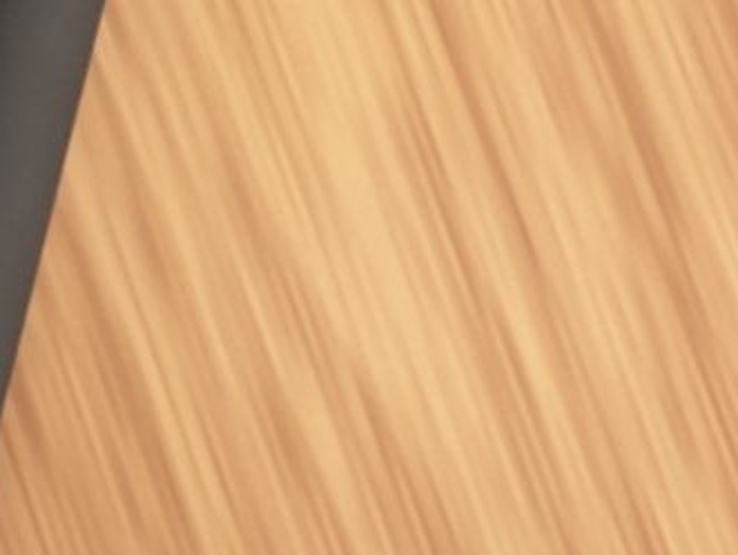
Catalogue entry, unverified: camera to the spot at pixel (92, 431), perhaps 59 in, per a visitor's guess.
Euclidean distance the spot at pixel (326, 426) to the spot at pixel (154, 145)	2.5 in.
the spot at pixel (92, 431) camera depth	13.3 in.
